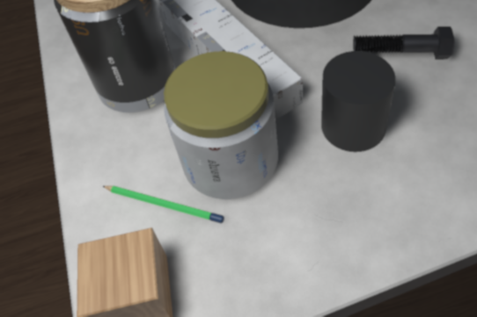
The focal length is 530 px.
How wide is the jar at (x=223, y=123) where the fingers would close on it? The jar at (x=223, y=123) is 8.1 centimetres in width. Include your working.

Actual span = 8.1 cm (as stated)
There's nothing to calculate: the width is 8.1 cm.
